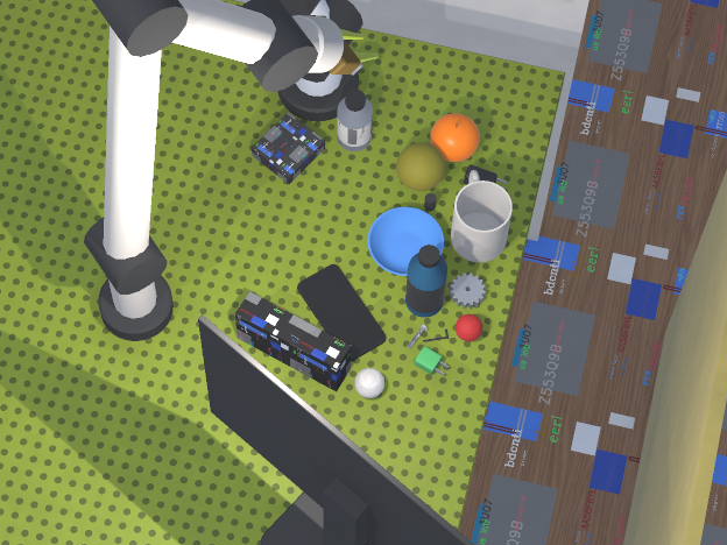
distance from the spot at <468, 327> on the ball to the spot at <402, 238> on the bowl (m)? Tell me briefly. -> About 0.19 m, straight-line.
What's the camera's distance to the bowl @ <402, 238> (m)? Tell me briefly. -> 3.09 m.
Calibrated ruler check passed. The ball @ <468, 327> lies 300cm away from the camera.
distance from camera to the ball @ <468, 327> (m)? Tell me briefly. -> It's 3 m away.
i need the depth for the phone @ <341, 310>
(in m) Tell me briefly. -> That's 3.04 m.
